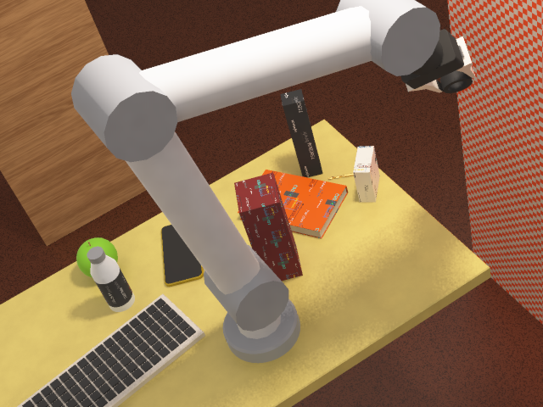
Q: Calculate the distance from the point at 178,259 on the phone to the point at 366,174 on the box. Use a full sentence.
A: A string stretched from the point at 178,259 on the phone to the point at 366,174 on the box would measure 38.9 cm.
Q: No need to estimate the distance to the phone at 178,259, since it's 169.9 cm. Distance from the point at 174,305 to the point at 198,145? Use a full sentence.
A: The point at 198,145 and the point at 174,305 are 156.7 cm apart.
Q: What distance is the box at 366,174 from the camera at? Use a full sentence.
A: The box at 366,174 sits 164.7 cm from the camera.
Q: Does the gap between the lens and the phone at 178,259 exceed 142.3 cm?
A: Yep.
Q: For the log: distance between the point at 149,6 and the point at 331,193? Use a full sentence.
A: The distance from the point at 149,6 to the point at 331,193 is 236.9 cm.
